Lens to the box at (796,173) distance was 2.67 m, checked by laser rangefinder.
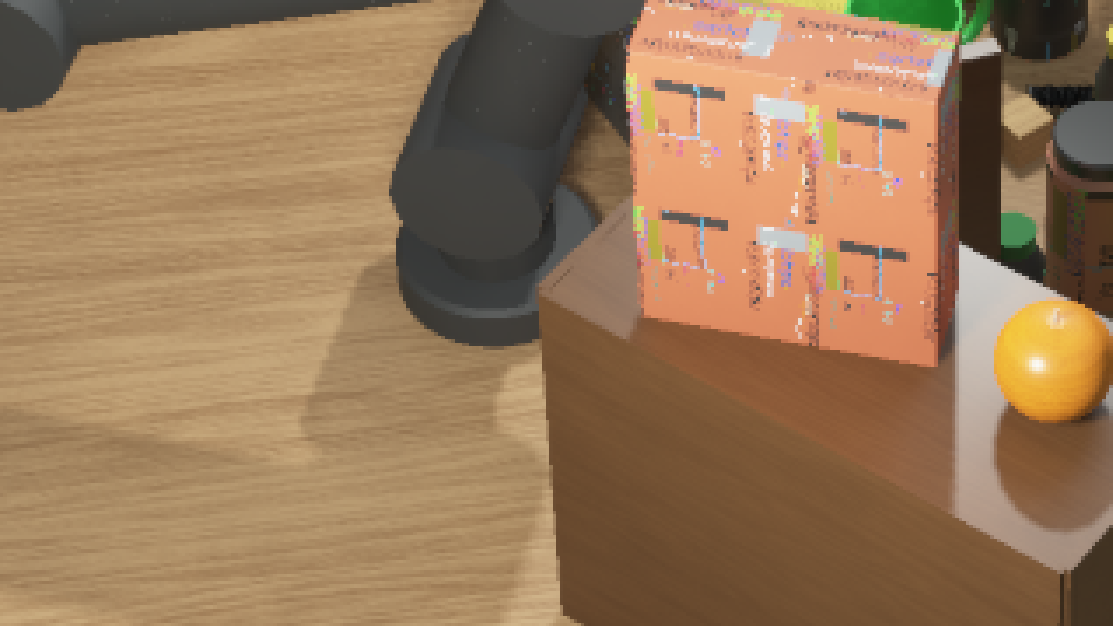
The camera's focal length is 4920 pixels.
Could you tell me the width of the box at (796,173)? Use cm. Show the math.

Depth = 267.0 cm (as stated)
Edge pixels: (632, 148), (957, 202)
Apparent size = sqrt((957 - 632)^2 + (202 - 148)^2) = 329 px
True size = depth * apparent size / focal length = 267.0 * 329 / 4920 = 17.9 cm
